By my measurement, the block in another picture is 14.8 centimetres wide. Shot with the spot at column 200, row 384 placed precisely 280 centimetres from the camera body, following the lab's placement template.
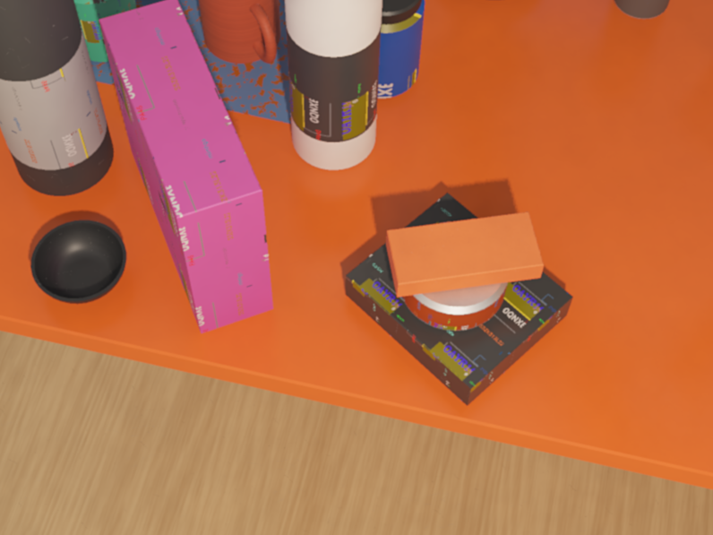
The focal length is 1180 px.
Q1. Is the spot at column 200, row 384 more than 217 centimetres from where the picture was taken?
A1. yes

